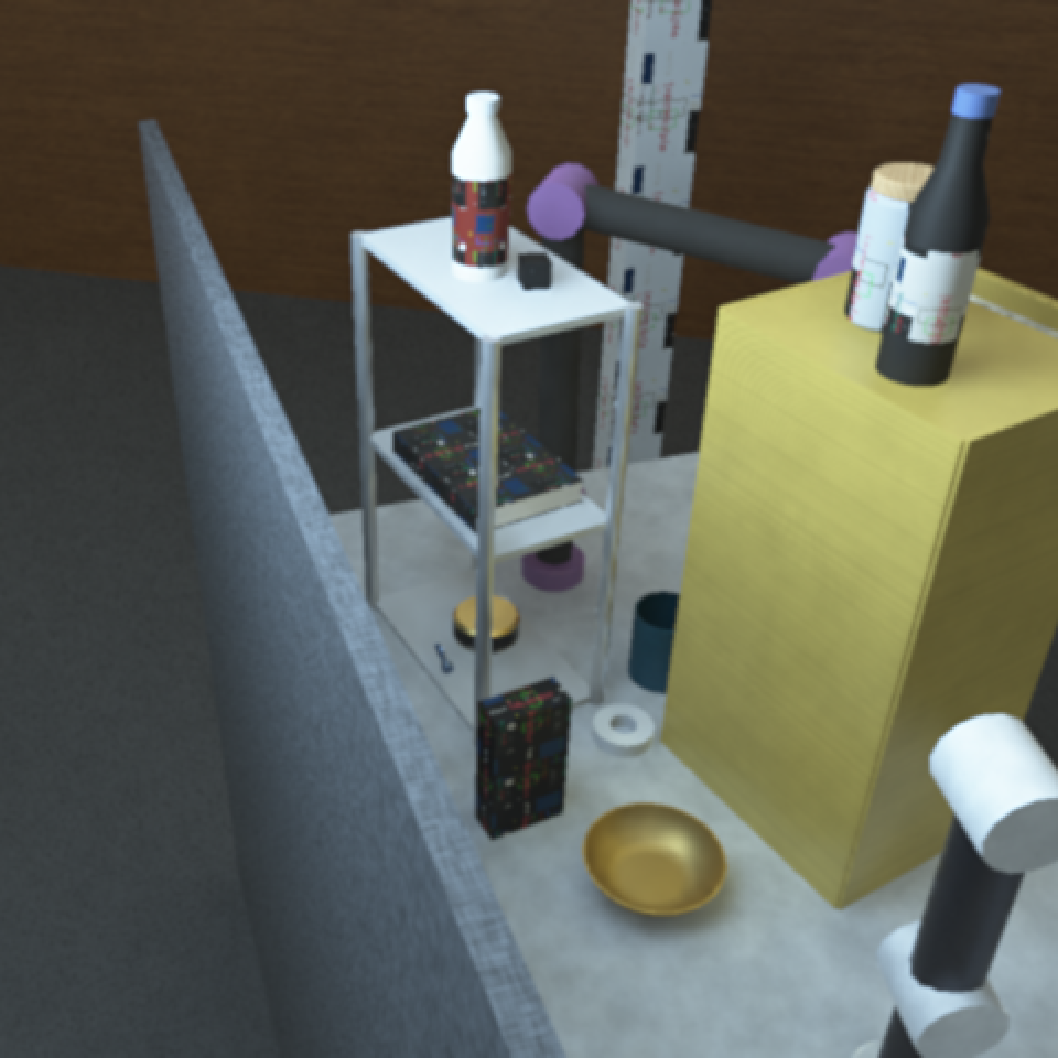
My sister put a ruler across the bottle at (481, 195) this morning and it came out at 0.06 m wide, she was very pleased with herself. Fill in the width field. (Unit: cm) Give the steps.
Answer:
Real size = 6.0 cm (given)
There's nothing to calculate: the width is 6.0 cm.
